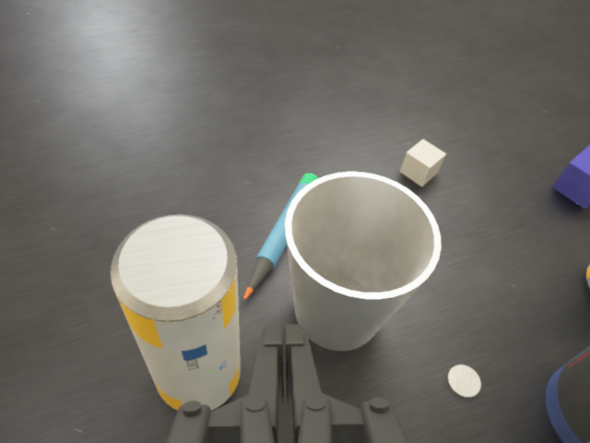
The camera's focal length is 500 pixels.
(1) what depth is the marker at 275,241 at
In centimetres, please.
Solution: 36.2
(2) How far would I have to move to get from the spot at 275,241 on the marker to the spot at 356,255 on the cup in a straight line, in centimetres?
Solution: 6
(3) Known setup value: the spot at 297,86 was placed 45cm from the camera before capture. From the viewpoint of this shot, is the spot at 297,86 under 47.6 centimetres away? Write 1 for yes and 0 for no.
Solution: 1
